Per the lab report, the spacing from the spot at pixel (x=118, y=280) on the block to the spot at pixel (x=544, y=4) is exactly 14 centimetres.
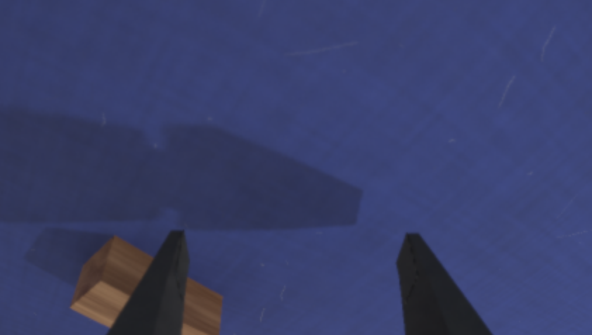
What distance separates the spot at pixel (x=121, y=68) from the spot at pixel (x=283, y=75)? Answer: Roughly 3.8 centimetres.
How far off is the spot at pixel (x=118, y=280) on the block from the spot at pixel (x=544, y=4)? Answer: 14 centimetres.
